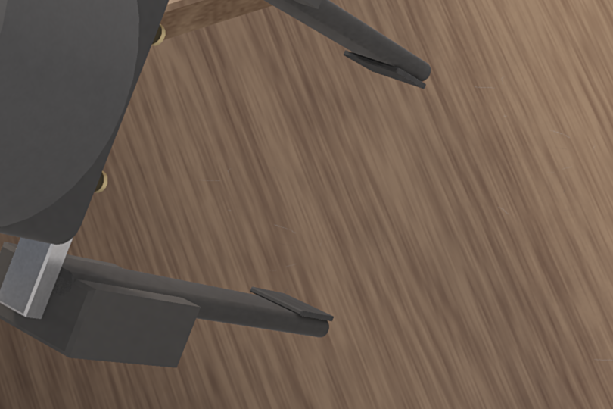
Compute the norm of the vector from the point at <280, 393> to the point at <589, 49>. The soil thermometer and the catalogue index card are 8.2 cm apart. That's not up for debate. 48.6 cm
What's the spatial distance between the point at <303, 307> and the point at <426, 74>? 7.8 cm
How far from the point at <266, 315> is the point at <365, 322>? 88.5 cm
